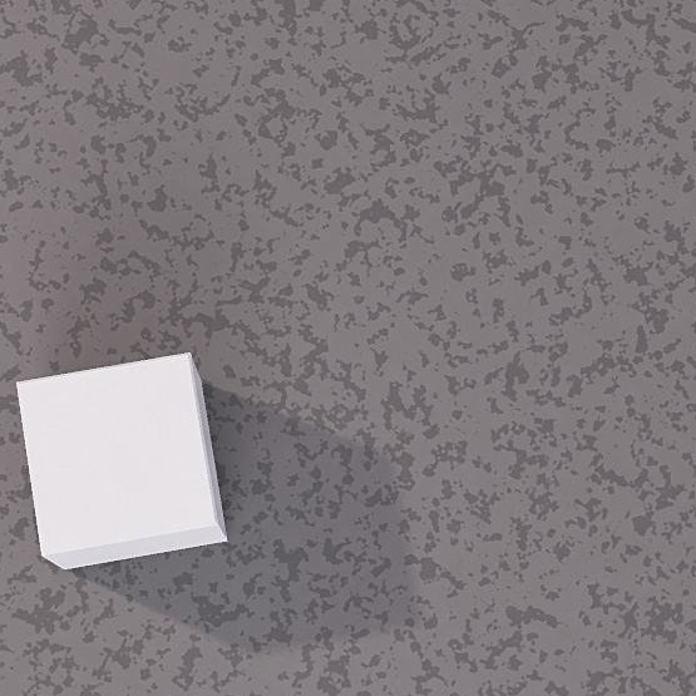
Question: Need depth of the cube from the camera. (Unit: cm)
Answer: 31.4

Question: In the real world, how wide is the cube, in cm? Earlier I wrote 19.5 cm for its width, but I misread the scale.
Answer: 2.8

